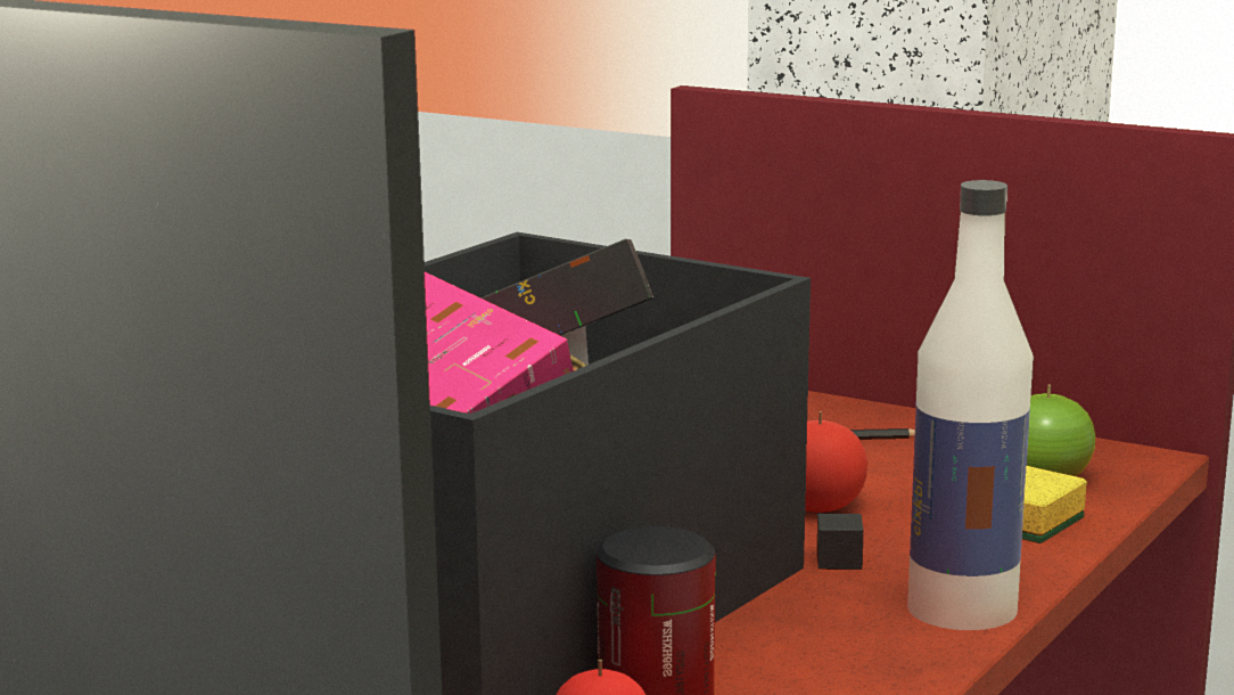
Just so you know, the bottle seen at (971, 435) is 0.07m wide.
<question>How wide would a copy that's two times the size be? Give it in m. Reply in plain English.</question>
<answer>Going by the figure you gave, it's 0.14m.</answer>
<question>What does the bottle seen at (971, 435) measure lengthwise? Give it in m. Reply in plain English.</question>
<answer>The true length of the bottle seen at (971, 435), not its pixel size, is 0.29m.</answer>
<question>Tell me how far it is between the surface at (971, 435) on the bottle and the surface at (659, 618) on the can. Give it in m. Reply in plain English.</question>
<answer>The distance from the surface at (971, 435) on the bottle to the surface at (659, 618) on the can is 0.25m.</answer>
